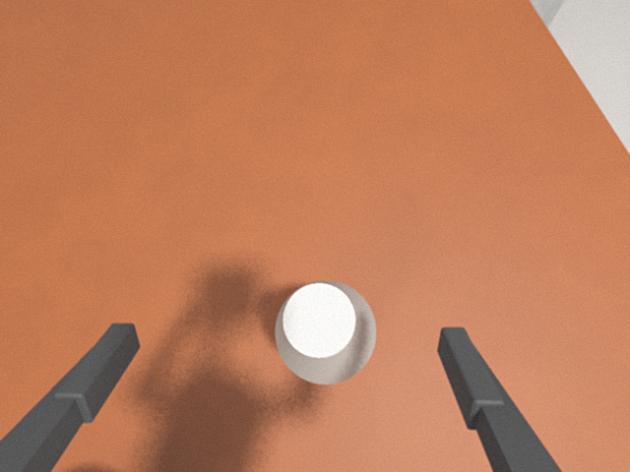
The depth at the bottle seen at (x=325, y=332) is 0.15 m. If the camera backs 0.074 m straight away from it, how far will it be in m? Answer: 0.224
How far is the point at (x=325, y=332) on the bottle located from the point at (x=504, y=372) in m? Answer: 0.204
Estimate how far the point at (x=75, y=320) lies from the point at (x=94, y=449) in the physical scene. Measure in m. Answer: 0.108
